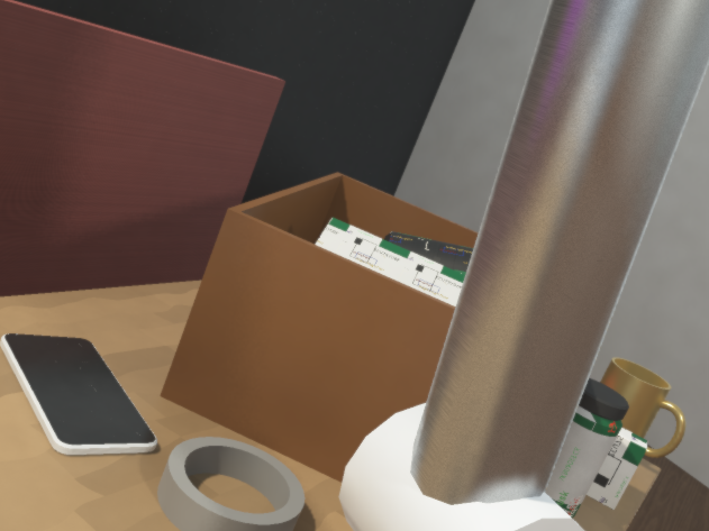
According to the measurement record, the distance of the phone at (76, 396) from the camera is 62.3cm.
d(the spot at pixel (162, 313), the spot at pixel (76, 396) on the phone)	24.1cm
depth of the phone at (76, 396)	62.3cm
